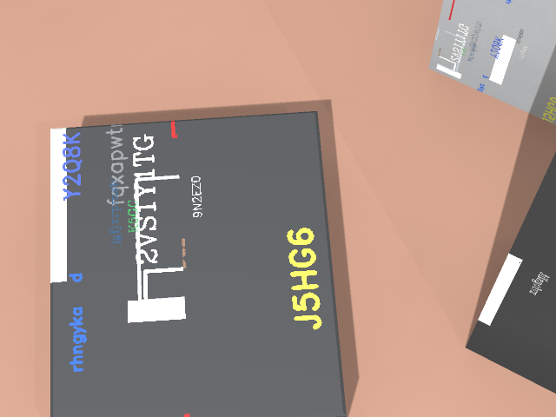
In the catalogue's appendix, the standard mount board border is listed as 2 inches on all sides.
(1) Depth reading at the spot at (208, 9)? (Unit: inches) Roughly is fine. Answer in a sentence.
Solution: I'd say 15 inches.
